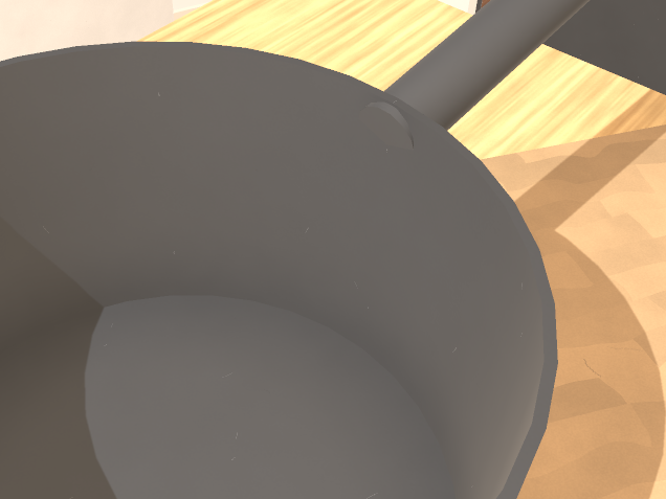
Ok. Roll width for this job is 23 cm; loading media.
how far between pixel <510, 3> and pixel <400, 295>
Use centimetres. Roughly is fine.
Estimated: 10 cm.
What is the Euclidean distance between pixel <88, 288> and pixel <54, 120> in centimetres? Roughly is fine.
The distance is about 8 cm.
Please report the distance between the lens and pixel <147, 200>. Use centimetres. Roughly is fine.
Maybe 31 cm.
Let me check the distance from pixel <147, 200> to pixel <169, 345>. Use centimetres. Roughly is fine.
Roughly 6 cm.
